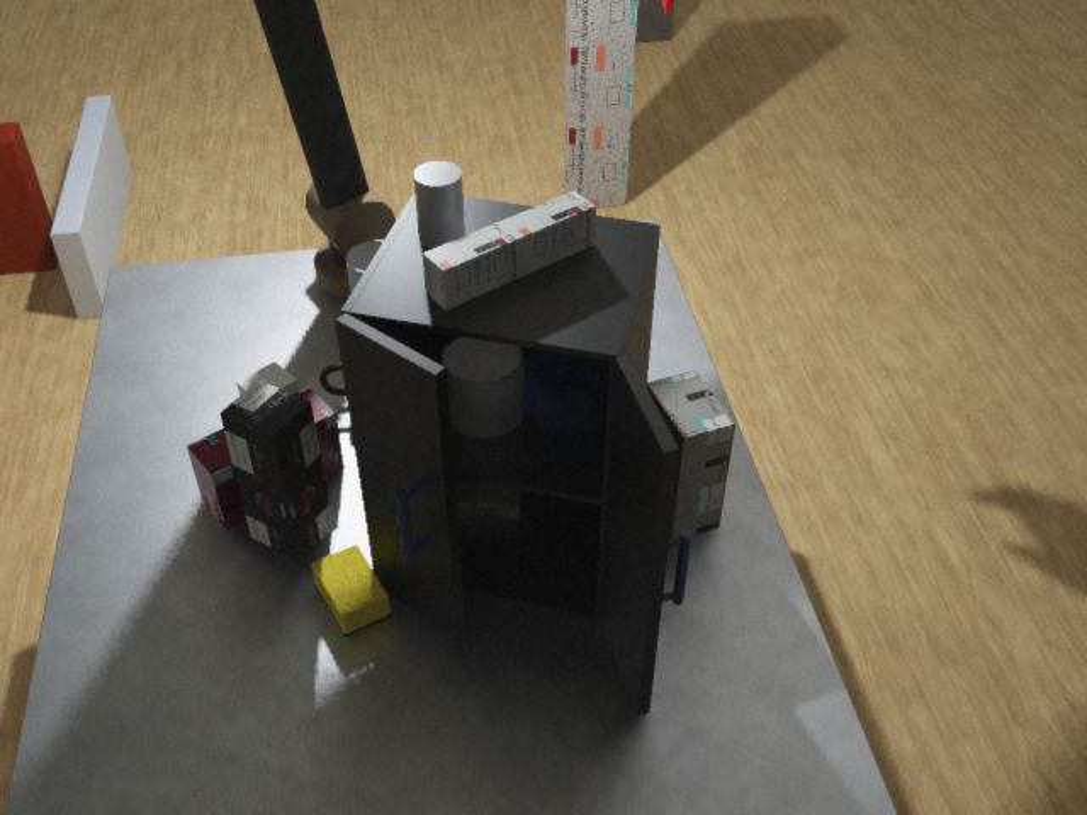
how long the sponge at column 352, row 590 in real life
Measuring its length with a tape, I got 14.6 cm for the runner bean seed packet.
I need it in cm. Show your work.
Distance ≈ 128.9 cm
Opposite edges: (334, 554), (369, 625)
Size in the image = √((369 - 334)² + (625 - 554)²) = 79 px
Focal length ≈ 1160 px
Real size = distance · size in the image / focal length = 128.9 · 79 / 1160 = 8.8 cm
